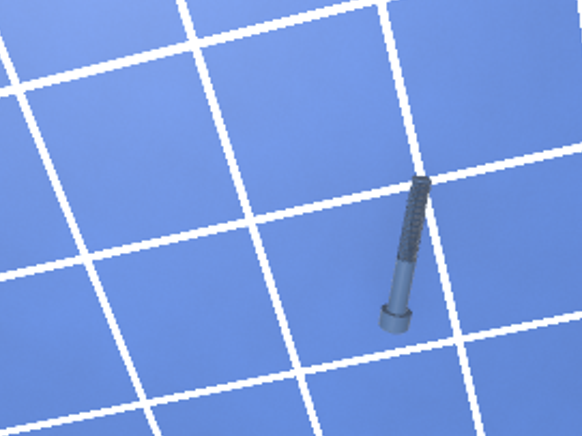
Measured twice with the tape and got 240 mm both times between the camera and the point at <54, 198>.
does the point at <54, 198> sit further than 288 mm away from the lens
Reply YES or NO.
NO
